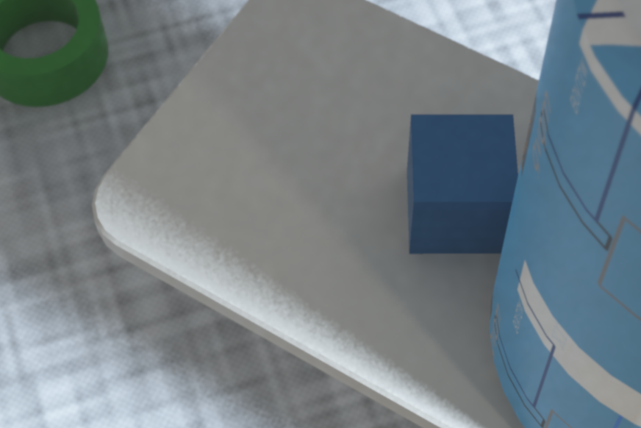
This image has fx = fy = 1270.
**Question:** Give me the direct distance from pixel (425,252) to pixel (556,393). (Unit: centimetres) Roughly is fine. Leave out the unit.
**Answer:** 7

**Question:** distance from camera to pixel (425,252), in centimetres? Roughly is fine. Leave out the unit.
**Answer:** 32

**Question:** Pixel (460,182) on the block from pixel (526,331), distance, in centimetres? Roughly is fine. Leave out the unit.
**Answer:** 5

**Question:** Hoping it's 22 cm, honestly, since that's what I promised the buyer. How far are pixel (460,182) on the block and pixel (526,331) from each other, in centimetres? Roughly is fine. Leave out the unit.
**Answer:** 5

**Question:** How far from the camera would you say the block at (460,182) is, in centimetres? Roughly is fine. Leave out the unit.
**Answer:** 30

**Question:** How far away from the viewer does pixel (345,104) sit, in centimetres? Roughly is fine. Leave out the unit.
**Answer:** 34

